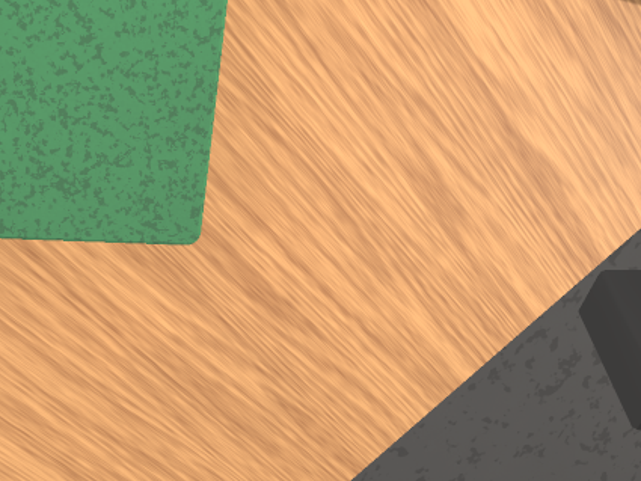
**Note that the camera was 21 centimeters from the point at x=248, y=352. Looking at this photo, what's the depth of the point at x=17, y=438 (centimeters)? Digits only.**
19

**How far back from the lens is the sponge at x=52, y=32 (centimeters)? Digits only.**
13

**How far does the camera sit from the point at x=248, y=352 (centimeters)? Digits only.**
21

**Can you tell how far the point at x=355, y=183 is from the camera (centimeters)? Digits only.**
20

